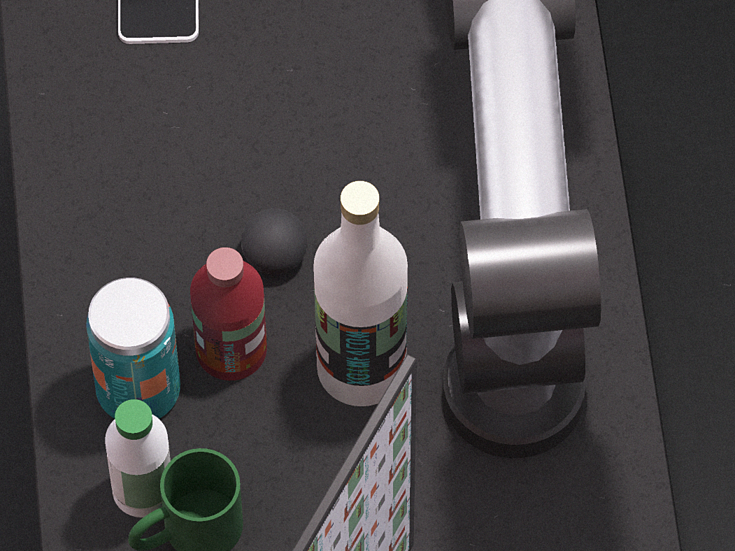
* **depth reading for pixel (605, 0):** 4.36 meters
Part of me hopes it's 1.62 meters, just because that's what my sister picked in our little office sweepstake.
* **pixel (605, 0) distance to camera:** 4.36 meters
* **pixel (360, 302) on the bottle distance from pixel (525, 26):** 0.26 meters
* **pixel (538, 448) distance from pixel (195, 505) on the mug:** 0.29 meters
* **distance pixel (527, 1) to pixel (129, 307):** 0.41 meters
